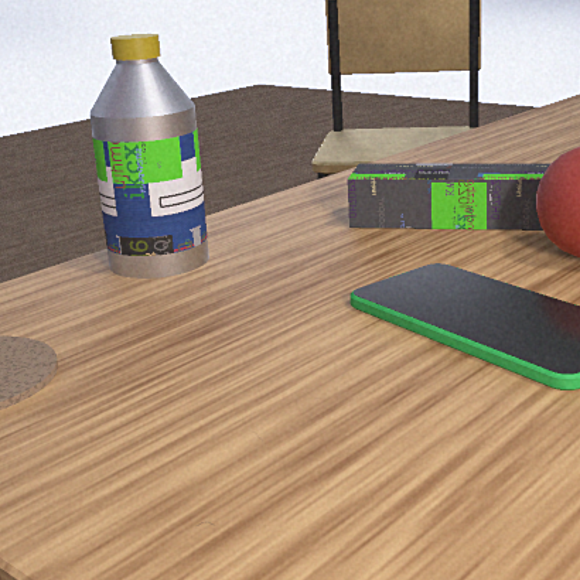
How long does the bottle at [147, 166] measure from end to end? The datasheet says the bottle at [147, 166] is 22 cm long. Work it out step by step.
Actual size ≈ 22.0 cm (as stated)
Answer: 22.0 cm
